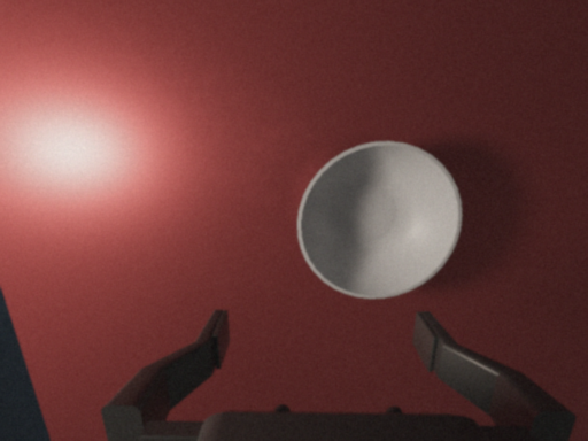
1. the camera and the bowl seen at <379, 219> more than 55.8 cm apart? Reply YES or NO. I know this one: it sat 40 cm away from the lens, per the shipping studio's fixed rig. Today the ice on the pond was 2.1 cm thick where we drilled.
NO
